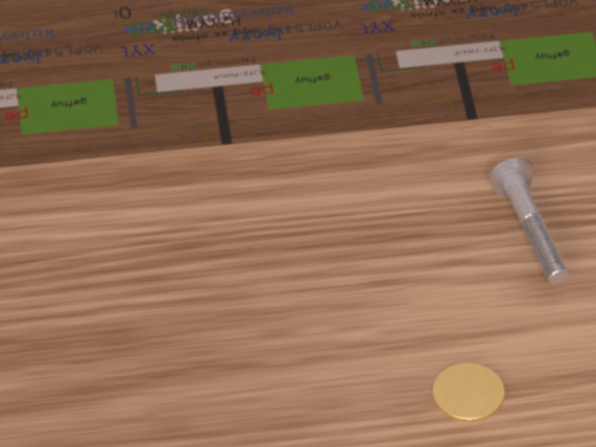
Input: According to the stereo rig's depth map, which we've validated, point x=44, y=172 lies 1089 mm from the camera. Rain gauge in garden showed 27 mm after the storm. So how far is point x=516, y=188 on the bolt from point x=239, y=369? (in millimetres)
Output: 126
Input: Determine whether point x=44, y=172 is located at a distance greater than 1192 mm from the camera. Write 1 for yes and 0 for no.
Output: 0
